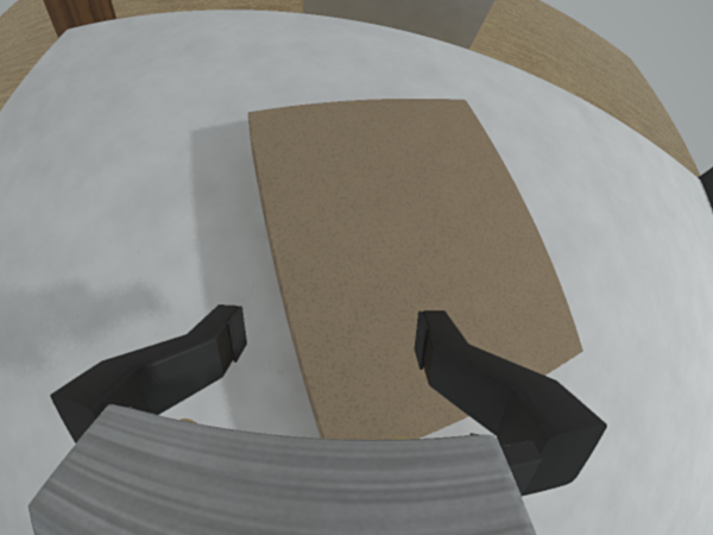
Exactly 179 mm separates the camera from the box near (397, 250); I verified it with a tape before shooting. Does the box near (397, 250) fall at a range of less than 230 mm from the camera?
yes
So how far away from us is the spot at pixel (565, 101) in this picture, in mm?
364 mm
